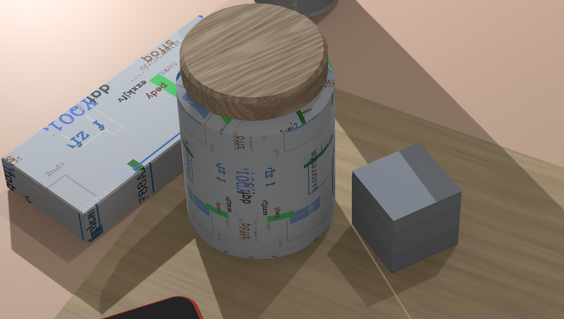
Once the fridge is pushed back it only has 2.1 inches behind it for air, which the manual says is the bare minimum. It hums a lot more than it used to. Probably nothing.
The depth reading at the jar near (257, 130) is 31 inches.
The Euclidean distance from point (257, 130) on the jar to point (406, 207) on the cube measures 4 inches.
